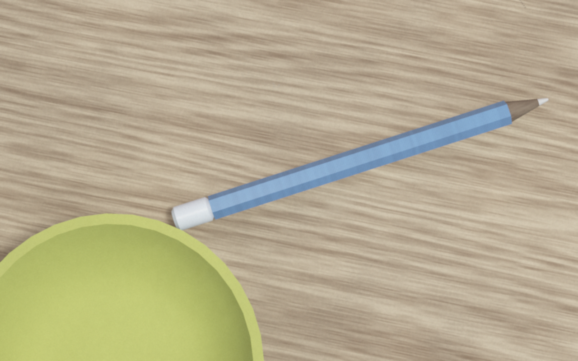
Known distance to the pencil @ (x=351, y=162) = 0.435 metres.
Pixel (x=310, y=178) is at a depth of 0.435 metres.
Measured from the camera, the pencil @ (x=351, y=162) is 0.435 metres away.
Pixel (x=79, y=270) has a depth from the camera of 0.432 metres.
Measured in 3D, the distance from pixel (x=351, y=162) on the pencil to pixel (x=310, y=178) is 0.013 metres.
